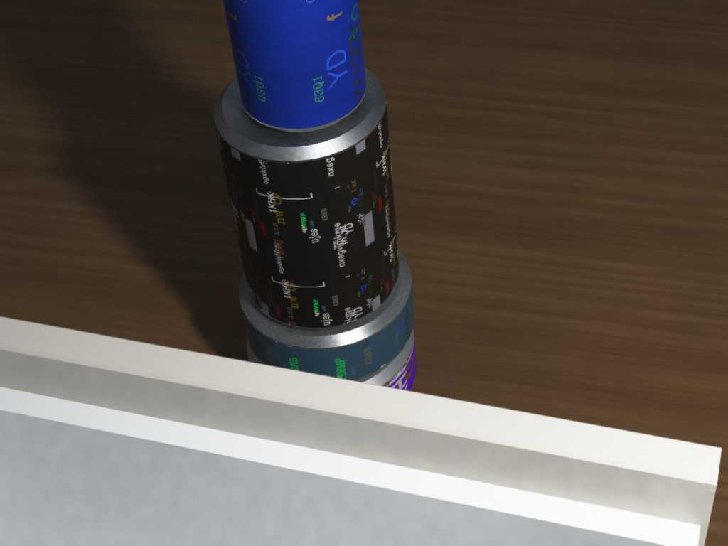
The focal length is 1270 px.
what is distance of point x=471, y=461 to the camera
Approximately 0.342 m.
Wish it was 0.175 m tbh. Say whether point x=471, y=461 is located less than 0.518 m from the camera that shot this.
Yes.
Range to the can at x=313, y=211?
Approximately 0.537 m.
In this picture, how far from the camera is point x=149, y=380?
Approximately 0.359 m.
